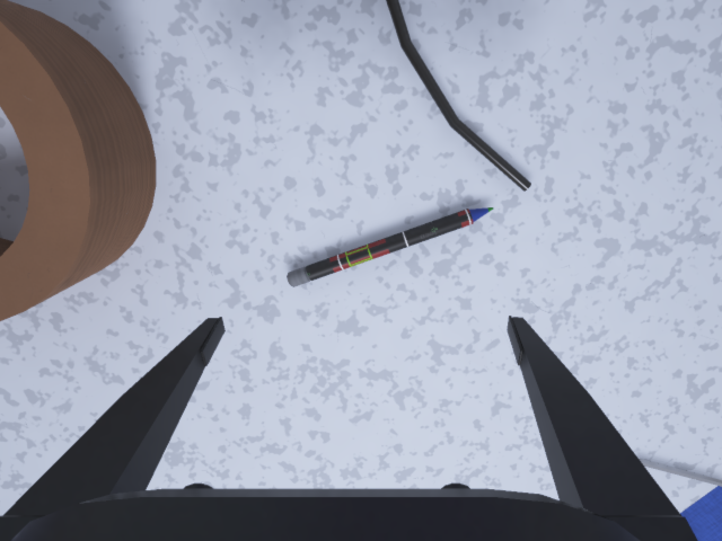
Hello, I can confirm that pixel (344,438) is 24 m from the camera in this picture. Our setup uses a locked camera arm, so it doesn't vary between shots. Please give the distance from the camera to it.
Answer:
About 24.2 centimetres, going by the photo. Is 24 m a typo?
